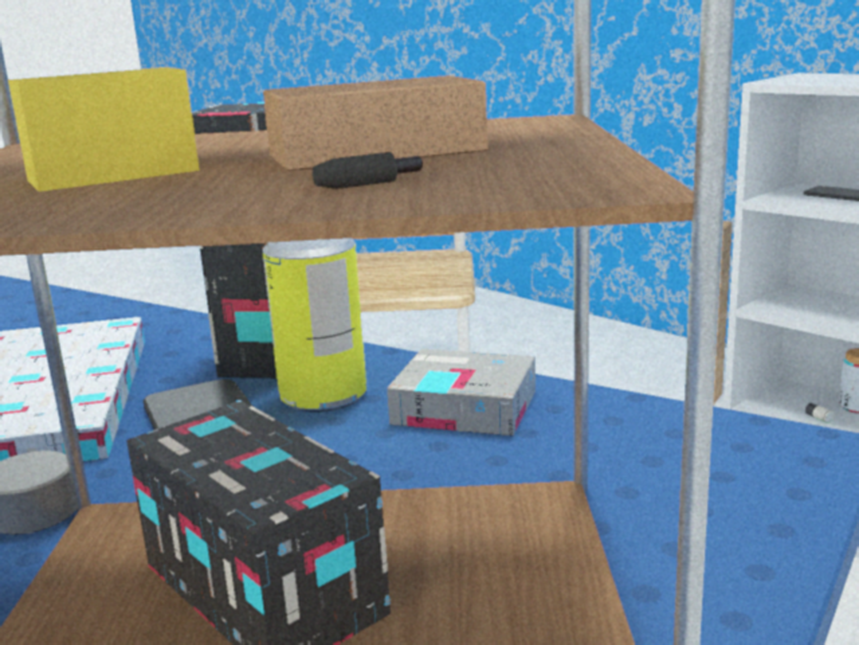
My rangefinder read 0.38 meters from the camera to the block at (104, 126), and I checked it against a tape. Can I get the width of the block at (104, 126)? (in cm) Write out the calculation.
Depth ≈ 38.0 cm (your figure)
Endpoints: (97, 73), (111, 181)
Apparent size = √((111 − 97)² + (181 − 73)²) = 109 px
Focal length ≈ 920 px
True size = depth × apparent size ÷ focal length = 38.0 × 109 ÷ 920 = 4.5 cm
